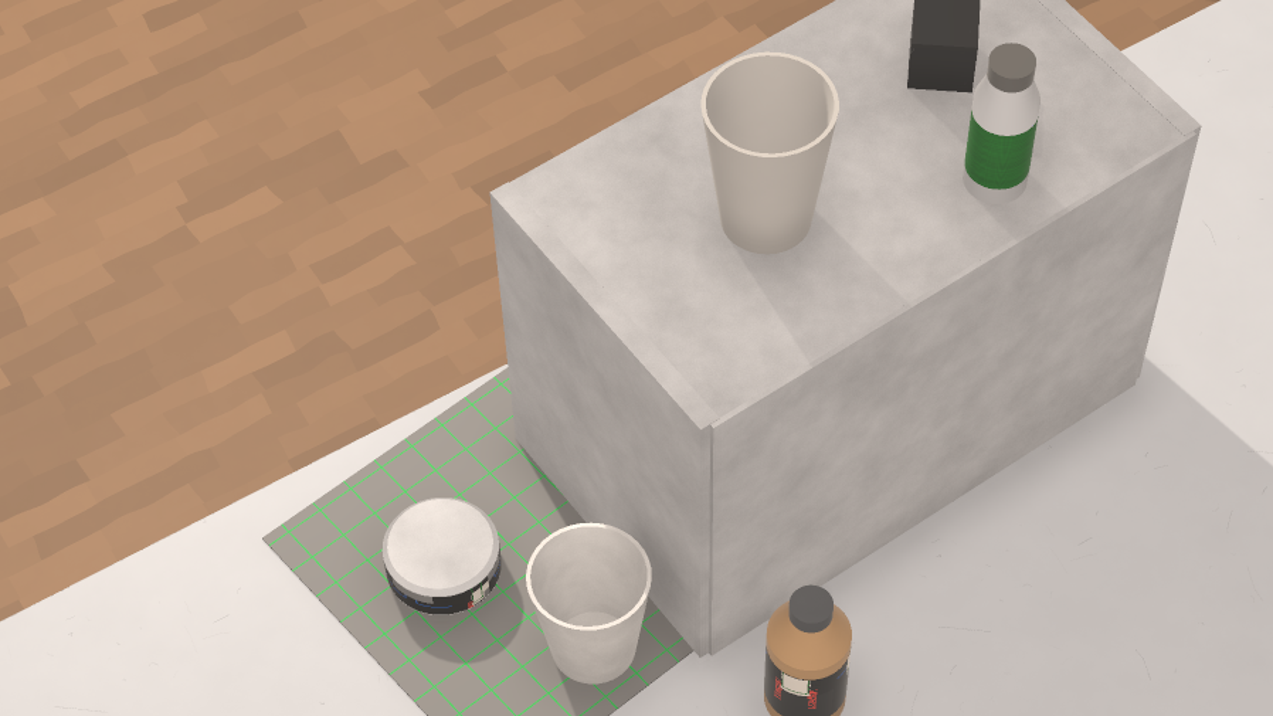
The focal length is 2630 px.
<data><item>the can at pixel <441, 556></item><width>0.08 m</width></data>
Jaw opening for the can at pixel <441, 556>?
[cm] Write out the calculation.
Physical span ≈ 8.0 cm (your figure)
Answer: 8.0 cm
